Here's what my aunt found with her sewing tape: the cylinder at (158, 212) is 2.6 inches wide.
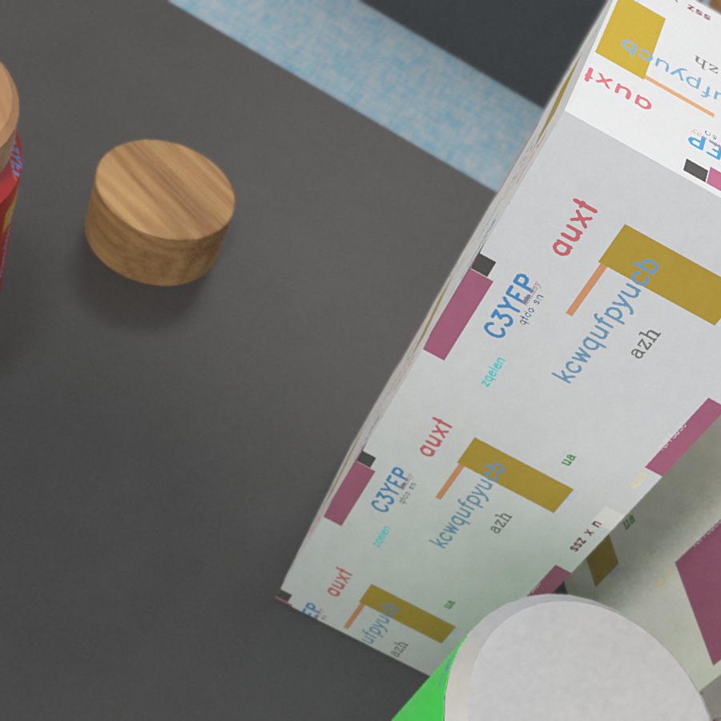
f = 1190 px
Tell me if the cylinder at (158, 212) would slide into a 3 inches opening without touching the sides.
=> Yes
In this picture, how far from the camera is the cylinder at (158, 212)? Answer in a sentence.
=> The depth is 22.9 inches.
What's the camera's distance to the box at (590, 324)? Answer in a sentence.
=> It's 14.4 inches away.
